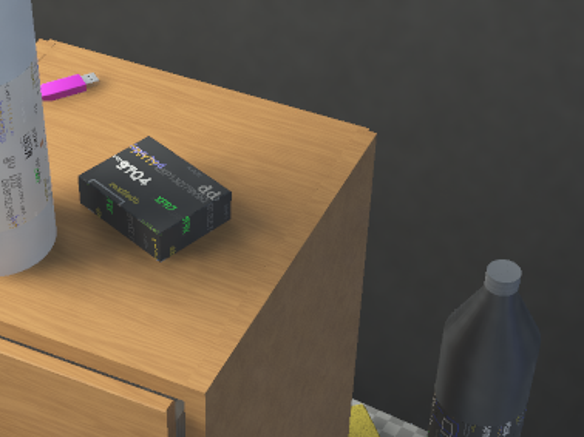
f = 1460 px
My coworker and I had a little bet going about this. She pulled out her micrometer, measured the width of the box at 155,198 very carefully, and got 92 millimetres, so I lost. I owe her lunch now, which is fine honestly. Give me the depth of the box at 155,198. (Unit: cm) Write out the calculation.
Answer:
Actual size: about 9.2 cm (given)
Opposite edges: (106, 161), (204, 233)
Apparent size = sqrt((204 - 106)^2 + (233 - 161)^2) = 122 px
Distance = focal length * actual size / apparent size = 1460 * 9.2 / 122 = 110.1 cm
